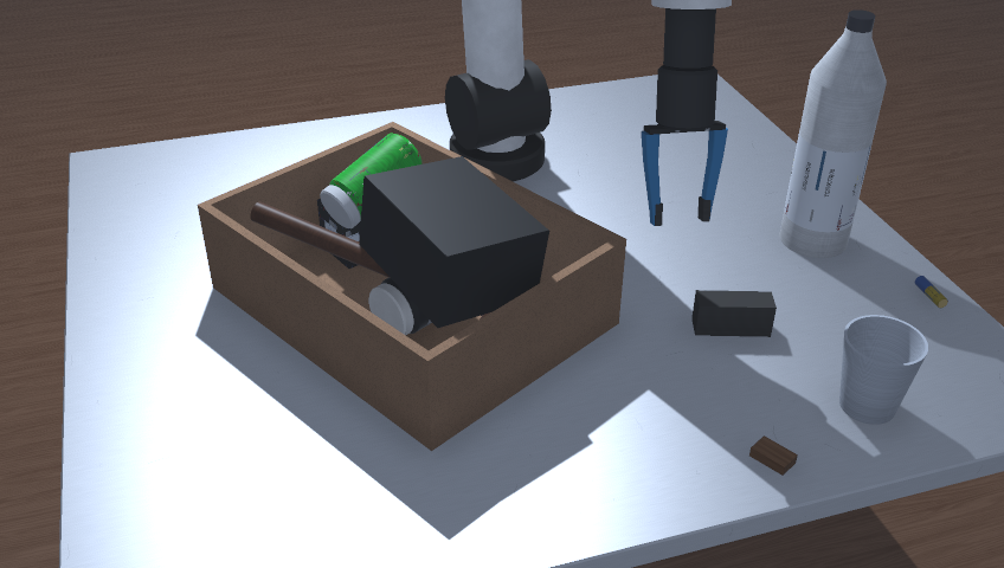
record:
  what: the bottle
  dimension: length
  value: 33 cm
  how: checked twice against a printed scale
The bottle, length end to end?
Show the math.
Real span ≈ 33.0 cm (your figure)
Answer: 33.0 cm
